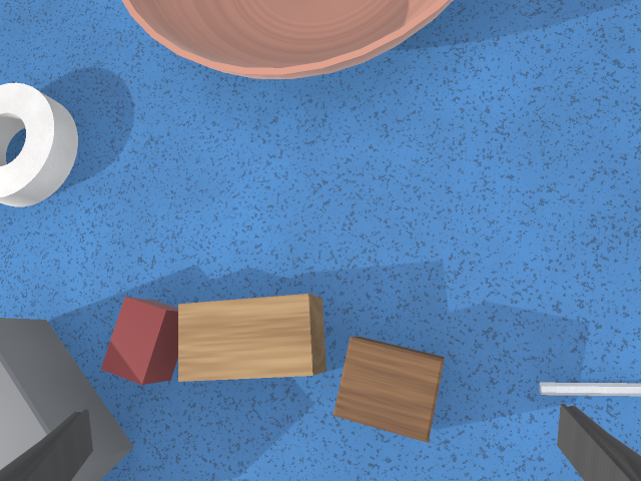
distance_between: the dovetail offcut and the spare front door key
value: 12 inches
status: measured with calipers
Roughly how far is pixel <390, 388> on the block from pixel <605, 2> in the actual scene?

8.1 inches.

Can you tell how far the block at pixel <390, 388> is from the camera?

8.1 inches.

